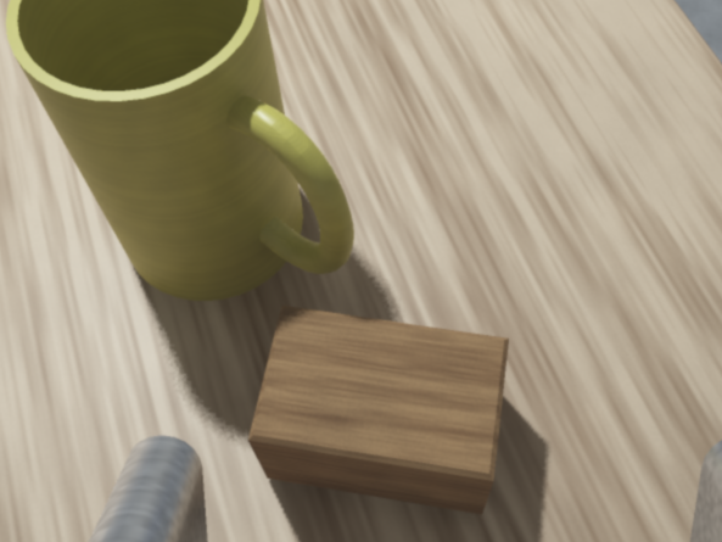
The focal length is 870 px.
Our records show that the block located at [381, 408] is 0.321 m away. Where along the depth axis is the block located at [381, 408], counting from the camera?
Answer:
0.321 m
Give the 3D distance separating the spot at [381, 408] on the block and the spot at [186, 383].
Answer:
0.109 m
